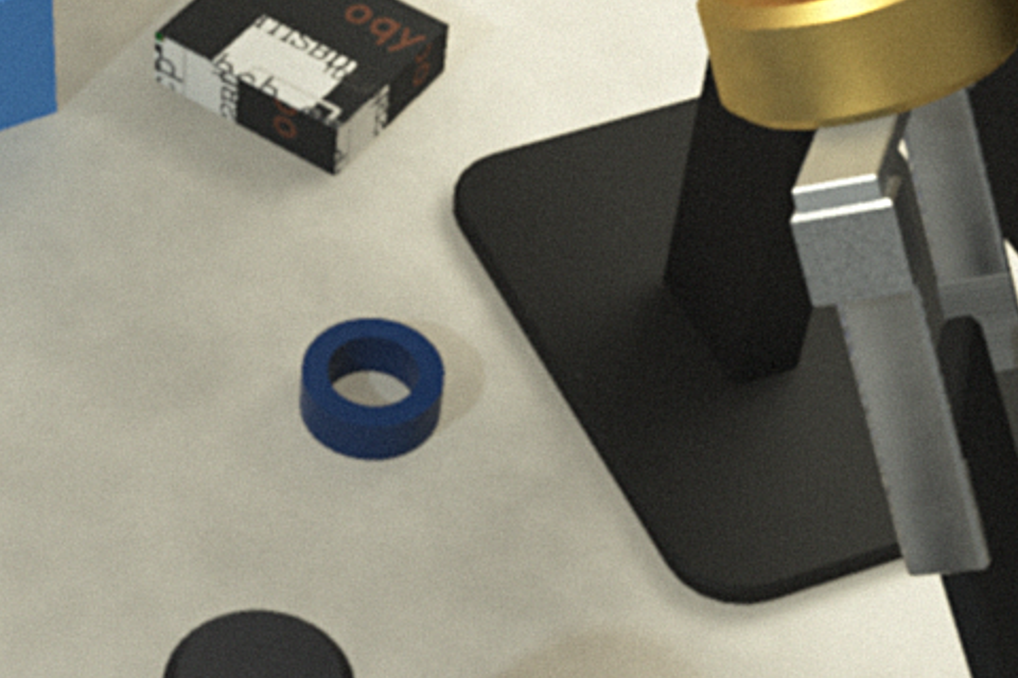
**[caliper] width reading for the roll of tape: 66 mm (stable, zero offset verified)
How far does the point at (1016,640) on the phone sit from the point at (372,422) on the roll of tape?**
449 mm

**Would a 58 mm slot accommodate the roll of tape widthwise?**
no

